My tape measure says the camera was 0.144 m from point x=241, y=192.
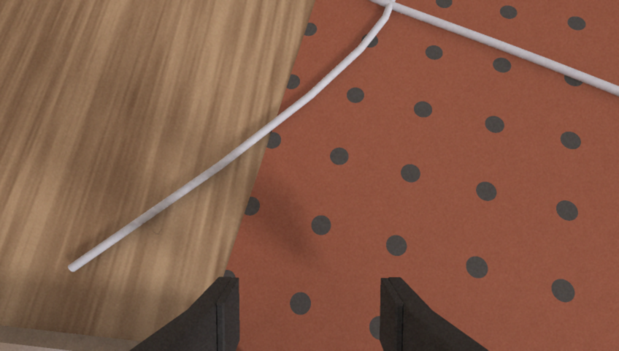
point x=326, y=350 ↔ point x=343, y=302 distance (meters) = 0.019
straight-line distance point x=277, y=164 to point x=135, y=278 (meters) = 0.081
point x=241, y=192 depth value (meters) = 0.144
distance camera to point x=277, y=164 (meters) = 0.146
